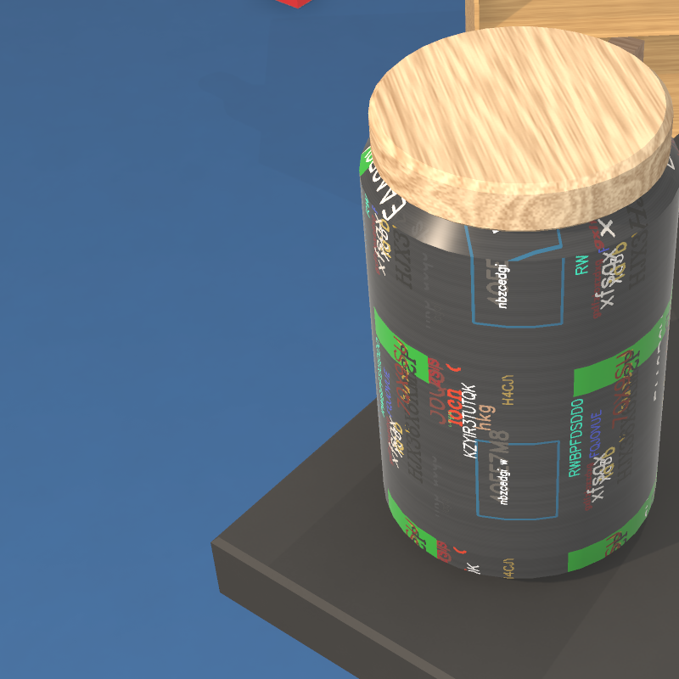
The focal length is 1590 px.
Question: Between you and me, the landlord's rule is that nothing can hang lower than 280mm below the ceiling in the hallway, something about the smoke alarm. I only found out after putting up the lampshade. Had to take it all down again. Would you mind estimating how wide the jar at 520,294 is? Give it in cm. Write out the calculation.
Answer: Depth ~ 44.3 cm
Endpoints: (368, 289), (670, 314)
Apparent span = sqrt((670 - 368)**2 + (314 - 289)**2) = 303 px
Real span = depth * apparent span / focal length = 44.3 * 303 / 1590 = 8.4 cm
